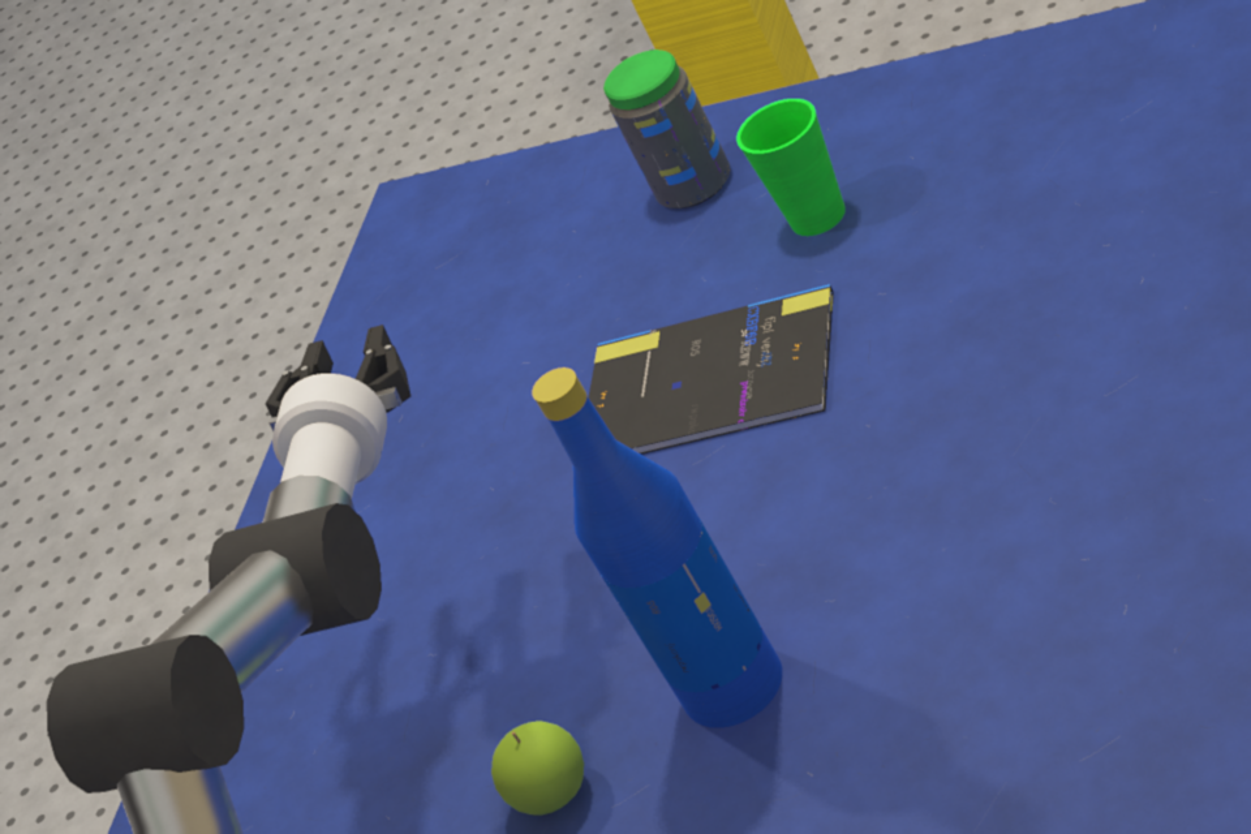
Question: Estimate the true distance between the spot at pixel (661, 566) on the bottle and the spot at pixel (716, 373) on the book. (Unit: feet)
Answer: Approx. 1.3 feet.

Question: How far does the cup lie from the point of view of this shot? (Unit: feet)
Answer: Approx. 6.2 feet.

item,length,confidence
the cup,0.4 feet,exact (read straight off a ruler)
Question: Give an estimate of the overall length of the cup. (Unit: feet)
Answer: 0.4 feet.

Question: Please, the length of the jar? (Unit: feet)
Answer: Approx. 0.5 feet.

